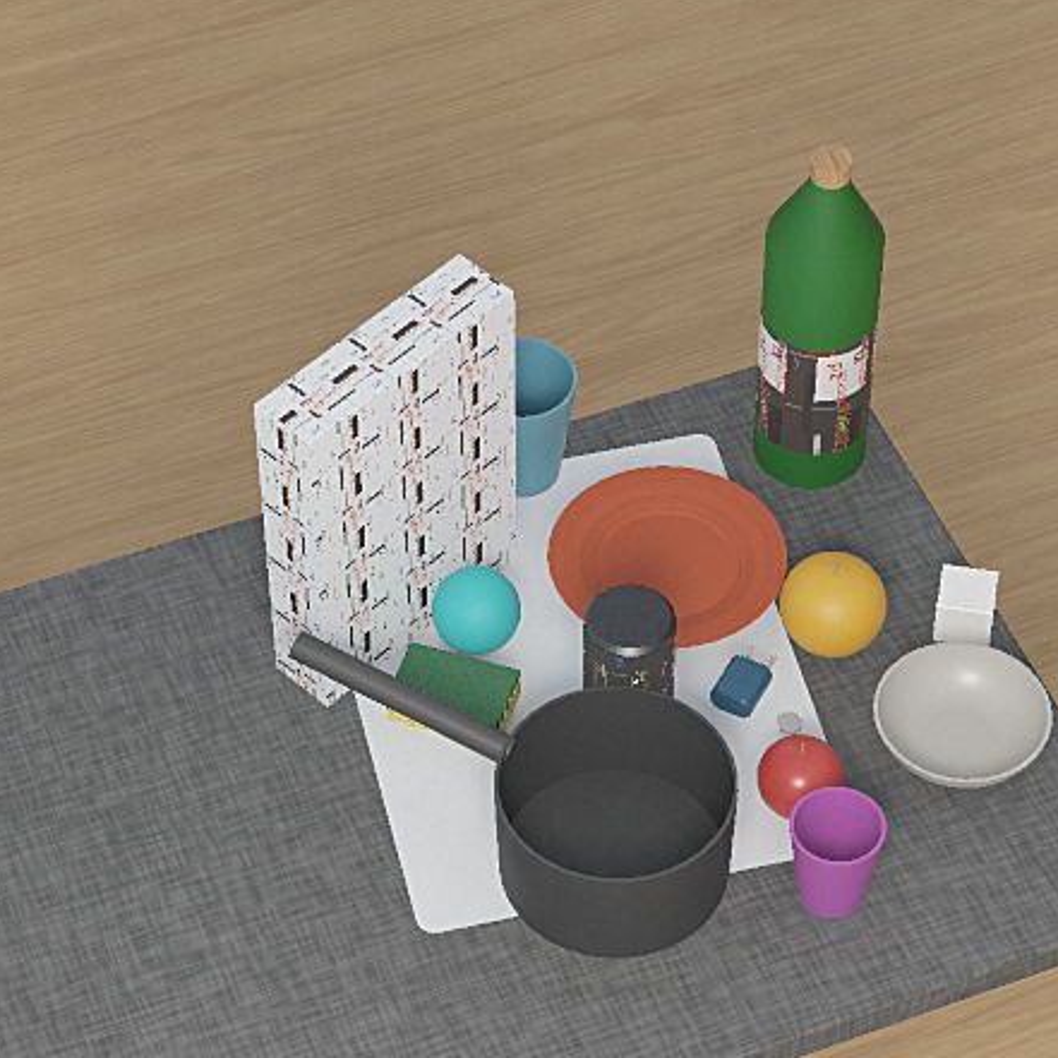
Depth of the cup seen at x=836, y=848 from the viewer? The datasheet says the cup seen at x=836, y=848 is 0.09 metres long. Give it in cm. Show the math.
True size: about 9.0 cm (your figure)
Opposite edges: (837, 788), (837, 915)
Size in the image = 915 - 788 = 127 px
Focal length: about 3760 px
Depth = focal length * true size / size in the image = 3760 * 9.0 / 127 = 266.5 cm
